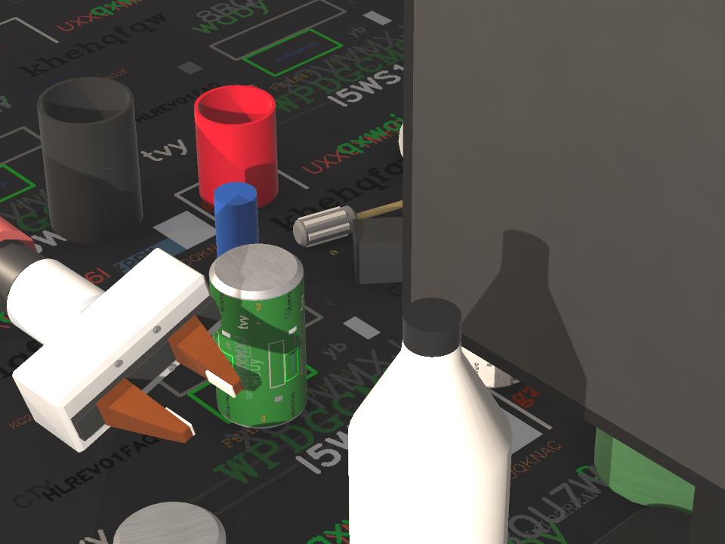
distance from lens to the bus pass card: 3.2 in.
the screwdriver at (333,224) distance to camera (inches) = 63.5
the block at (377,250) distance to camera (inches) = 61.4
